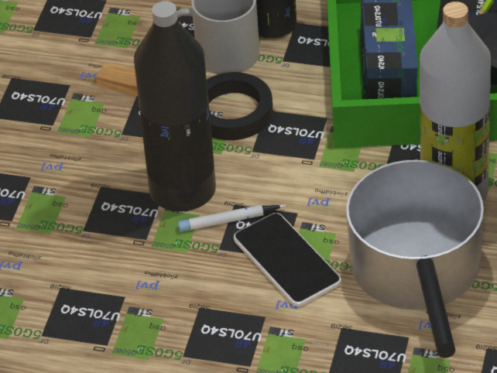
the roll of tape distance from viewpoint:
10.3 ft
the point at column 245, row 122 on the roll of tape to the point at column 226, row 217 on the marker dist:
0.5 ft
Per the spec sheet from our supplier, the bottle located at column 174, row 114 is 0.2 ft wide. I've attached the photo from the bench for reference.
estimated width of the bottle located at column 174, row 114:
0.2 ft
